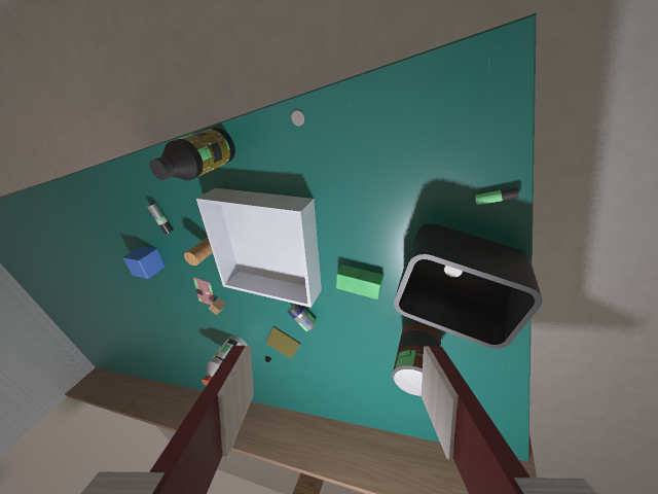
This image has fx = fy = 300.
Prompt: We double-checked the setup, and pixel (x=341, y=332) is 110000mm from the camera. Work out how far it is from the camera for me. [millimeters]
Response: That 110000mm doesn't fit this picture. I'd estimate 675mm.

